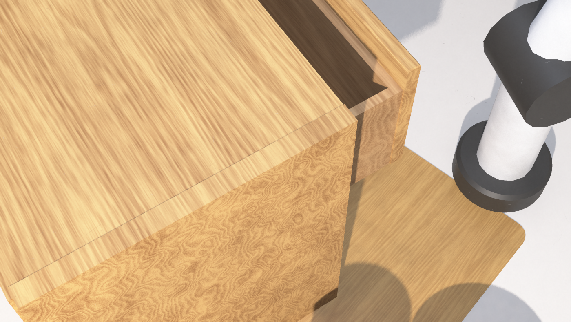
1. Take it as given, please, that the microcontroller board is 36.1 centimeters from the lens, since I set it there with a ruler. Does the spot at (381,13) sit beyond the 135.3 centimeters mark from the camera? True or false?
False.
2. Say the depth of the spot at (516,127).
79.1 centimeters.
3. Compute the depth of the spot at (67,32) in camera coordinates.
61.1 centimeters.
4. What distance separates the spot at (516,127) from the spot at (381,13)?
30.3 centimeters.
